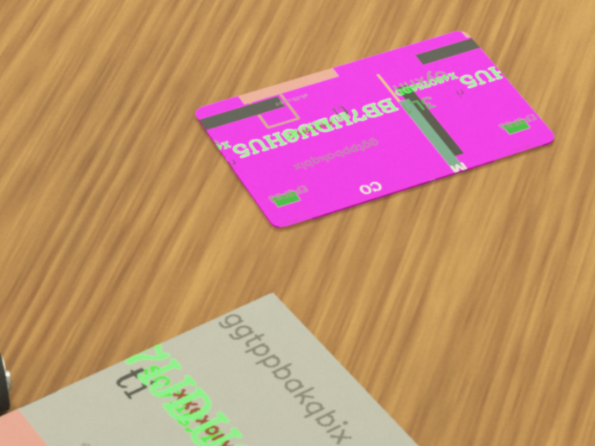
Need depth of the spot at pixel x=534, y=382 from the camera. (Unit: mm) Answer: 630
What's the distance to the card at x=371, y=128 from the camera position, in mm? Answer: 699
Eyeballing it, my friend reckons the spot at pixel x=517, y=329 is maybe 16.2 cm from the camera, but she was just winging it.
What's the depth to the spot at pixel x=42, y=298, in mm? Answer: 649
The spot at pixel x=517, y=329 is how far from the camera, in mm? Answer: 643
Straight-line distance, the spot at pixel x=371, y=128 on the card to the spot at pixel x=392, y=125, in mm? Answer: 6
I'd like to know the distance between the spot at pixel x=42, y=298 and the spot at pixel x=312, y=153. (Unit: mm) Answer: 90
